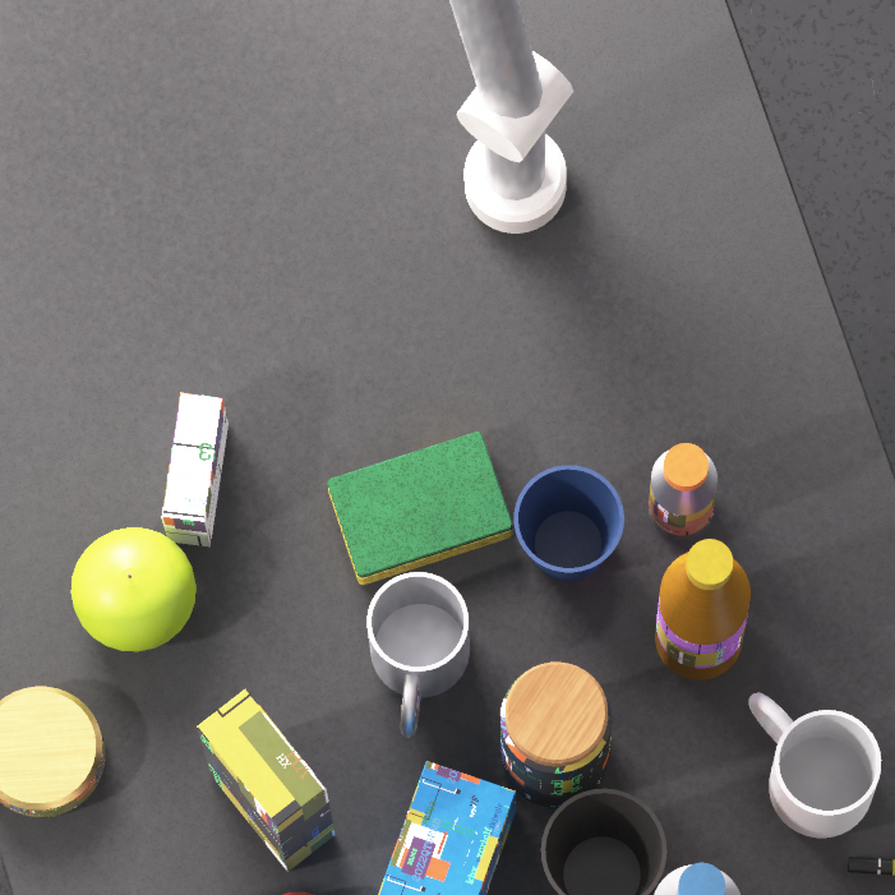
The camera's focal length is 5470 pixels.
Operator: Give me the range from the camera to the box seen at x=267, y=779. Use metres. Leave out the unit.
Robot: 3.54
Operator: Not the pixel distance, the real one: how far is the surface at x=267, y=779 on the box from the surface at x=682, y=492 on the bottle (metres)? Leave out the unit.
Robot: 0.35
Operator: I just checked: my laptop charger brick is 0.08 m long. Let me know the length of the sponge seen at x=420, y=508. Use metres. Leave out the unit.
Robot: 0.11
